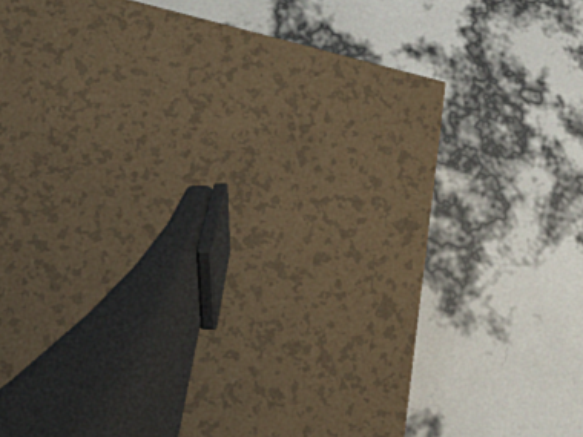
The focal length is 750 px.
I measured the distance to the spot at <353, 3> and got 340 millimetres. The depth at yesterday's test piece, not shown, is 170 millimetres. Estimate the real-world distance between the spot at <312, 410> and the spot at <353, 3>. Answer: roughly 186 millimetres
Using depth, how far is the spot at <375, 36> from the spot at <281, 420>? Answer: roughly 179 millimetres
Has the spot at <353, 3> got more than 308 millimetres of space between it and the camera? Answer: yes
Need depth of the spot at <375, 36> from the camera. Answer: roughly 338 millimetres
